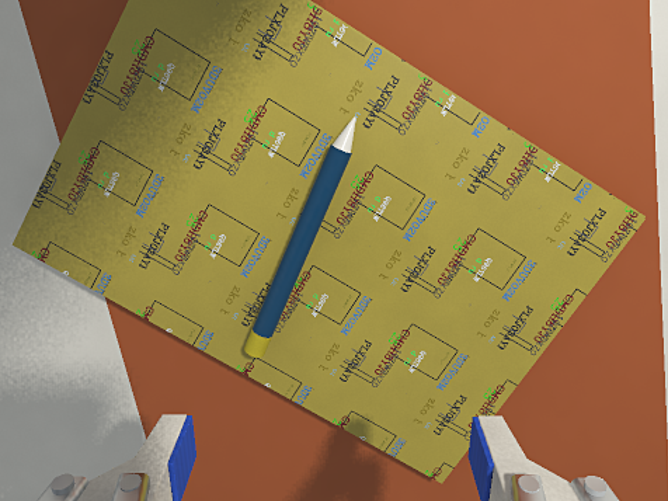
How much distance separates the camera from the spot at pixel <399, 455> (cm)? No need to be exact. 25
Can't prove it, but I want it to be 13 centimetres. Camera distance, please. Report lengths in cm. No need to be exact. 25
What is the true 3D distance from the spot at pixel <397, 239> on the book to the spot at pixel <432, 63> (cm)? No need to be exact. 7
